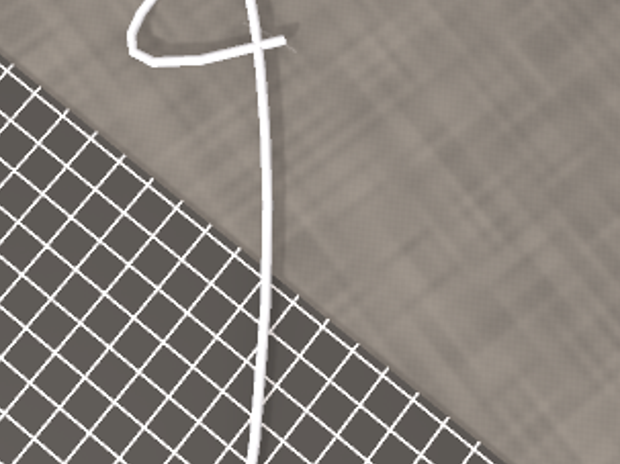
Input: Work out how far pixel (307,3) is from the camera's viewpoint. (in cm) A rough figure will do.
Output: It's about 30 cm away.
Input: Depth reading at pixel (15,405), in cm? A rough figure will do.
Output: Approximately 26 cm.
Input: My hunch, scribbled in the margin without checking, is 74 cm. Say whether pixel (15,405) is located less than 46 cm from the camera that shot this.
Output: Yes
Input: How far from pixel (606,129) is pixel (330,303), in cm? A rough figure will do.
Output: The distance is about 11 cm.
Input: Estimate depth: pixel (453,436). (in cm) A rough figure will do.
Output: The camera is 29 cm from pixel (453,436).
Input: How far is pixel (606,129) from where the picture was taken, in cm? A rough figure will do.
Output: Estimated at 32 cm.
